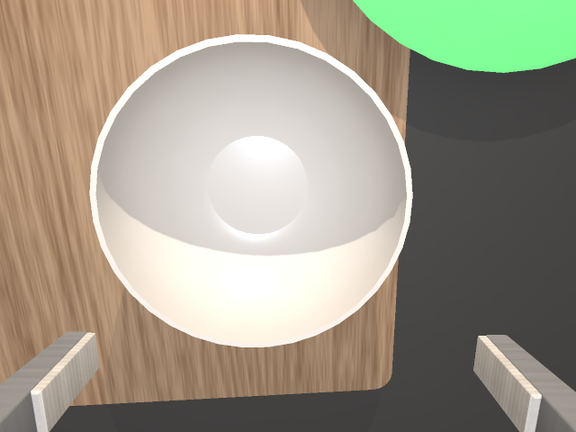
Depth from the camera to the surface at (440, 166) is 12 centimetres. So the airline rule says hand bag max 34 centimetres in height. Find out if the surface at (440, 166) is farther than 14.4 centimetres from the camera No
